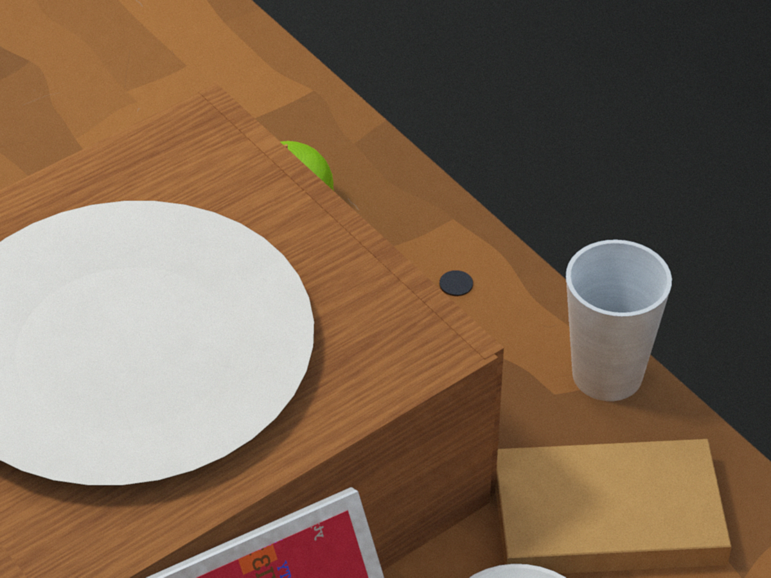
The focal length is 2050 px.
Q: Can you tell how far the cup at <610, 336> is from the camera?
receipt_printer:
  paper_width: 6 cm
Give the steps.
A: Actual span ≈ 11.5 cm
Endpoints: (618, 240), (618, 399)
Span in the image = 399 - 240 = 159 px
Distance = focal length · actual span / span in the image = 2050 · 11.5 / 159 = 148.3 cm
